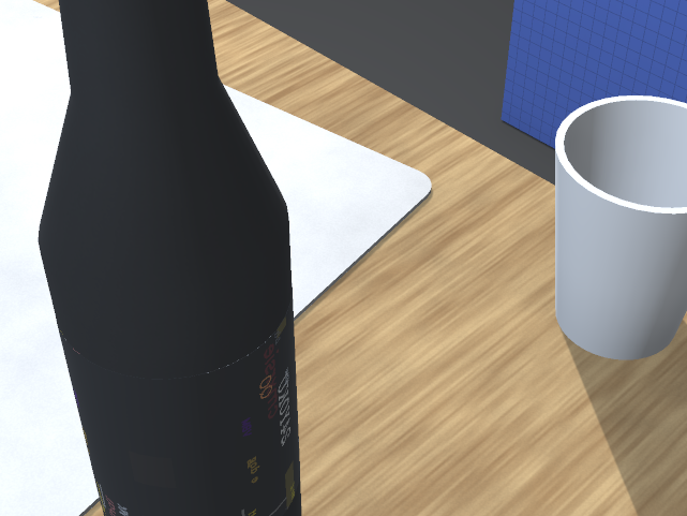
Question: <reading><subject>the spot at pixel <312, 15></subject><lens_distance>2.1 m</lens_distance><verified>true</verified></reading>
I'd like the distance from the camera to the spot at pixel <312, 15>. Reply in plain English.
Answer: The scene depth at the spot at pixel <312, 15> is 2.1 m.

